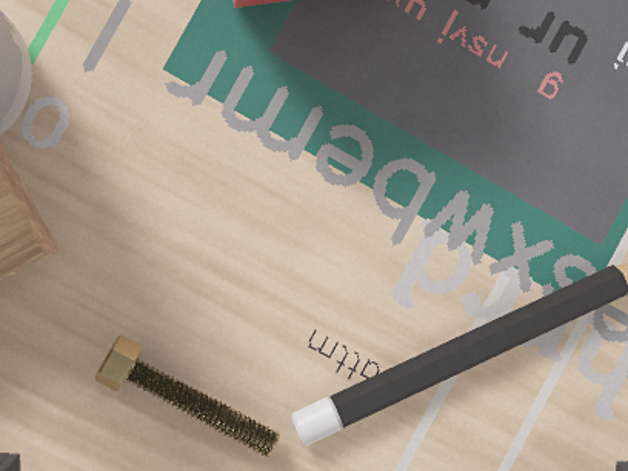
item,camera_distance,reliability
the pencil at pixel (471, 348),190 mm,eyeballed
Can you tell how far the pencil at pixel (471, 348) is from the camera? 262 mm
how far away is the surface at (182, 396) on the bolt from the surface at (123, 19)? 105 mm
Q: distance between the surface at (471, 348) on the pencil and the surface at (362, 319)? 32 mm
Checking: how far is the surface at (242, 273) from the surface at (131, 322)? 34 mm
